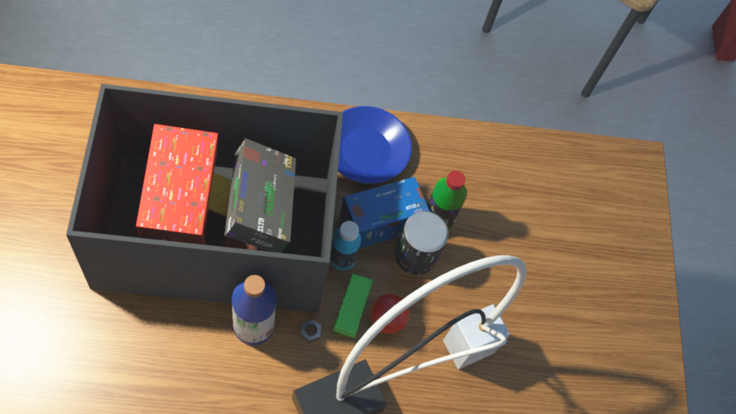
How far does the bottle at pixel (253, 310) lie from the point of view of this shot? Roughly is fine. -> 1.3m.
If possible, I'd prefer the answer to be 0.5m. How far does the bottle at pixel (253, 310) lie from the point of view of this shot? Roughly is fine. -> 1.3m.
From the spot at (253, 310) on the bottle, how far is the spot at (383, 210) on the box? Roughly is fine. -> 0.3m.
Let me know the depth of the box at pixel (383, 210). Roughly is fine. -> 1.5m.
